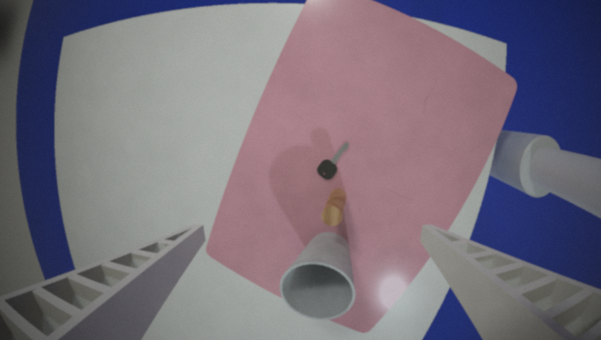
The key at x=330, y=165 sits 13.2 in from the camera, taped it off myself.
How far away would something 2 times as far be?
26.4 in
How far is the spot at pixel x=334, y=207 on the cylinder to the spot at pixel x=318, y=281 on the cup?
5.2 in
